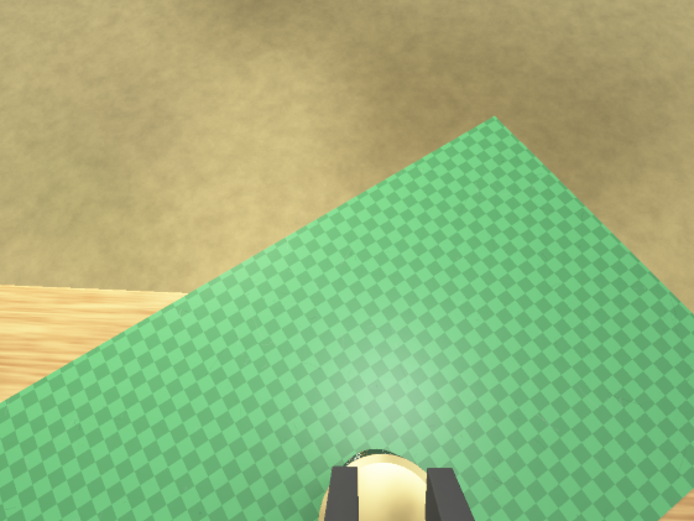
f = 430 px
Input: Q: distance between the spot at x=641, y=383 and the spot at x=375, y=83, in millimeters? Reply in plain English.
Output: Taking depth into account, the spot at x=641, y=383 and the spot at x=375, y=83 are 1385 mm apart.
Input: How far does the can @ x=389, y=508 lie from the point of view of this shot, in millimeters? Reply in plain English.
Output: Along the camera's viewing axis, the can @ x=389, y=508 is 211 mm out.
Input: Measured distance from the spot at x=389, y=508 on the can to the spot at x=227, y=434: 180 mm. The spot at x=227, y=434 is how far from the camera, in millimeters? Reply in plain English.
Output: Relative to the camera, the spot at x=227, y=434 sits at a depth of 350 mm.
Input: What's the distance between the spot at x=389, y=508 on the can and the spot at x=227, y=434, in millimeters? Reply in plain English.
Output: Measured point to point, the spot at x=389, y=508 on the can and the spot at x=227, y=434 are 180 mm apart.
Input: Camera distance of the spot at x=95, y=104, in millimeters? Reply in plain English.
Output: Seen from the camera, the spot at x=95, y=104 lies at a depth of 1557 mm.
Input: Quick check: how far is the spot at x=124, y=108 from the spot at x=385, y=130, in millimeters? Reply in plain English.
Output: The Euclidean distance from the spot at x=124, y=108 to the spot at x=385, y=130 measures 940 mm.
